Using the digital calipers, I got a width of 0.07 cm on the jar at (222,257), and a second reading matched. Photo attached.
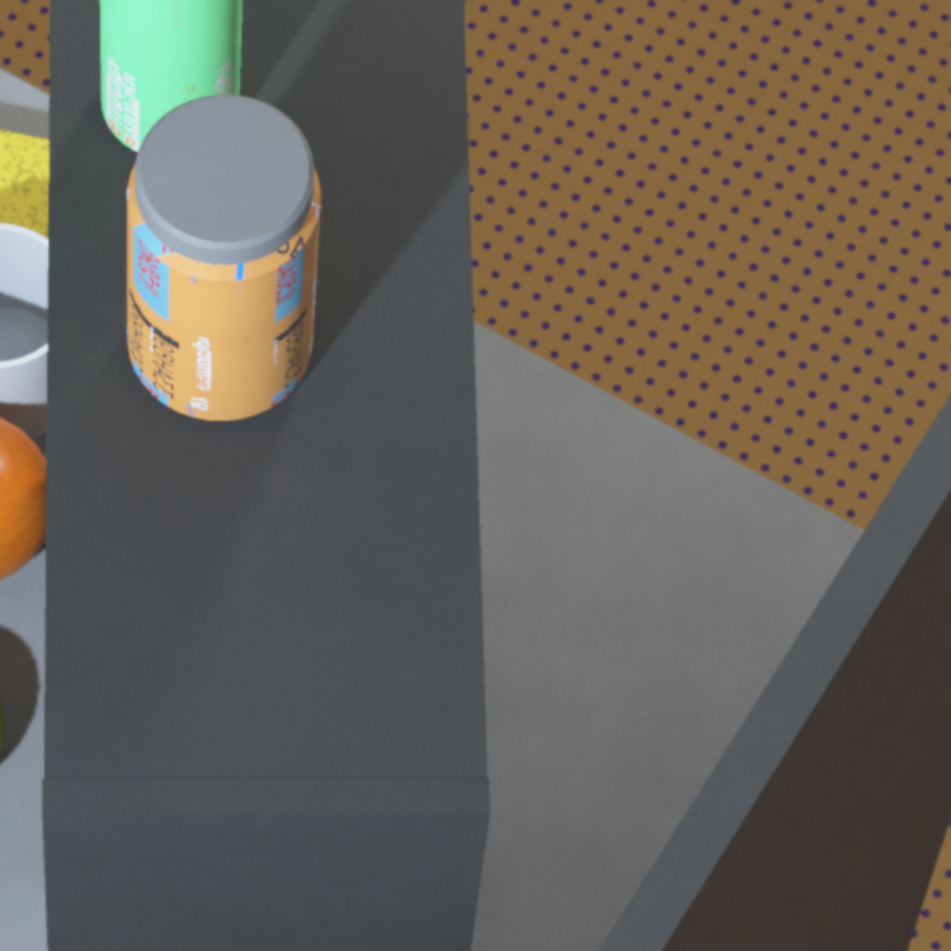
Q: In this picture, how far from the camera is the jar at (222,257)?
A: 1.99 meters
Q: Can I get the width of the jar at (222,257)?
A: 0.07 cm can't be right. It looks like about 0.07 meters.
